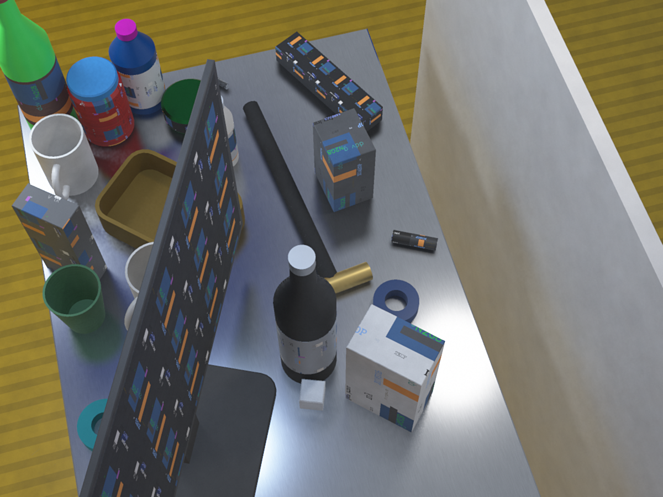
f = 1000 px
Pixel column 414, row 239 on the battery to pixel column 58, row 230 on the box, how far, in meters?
0.49
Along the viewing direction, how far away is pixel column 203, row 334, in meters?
1.197
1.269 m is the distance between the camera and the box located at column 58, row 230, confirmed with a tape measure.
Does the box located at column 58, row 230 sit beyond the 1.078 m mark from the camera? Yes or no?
Yes
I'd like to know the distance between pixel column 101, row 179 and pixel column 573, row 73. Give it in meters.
0.719
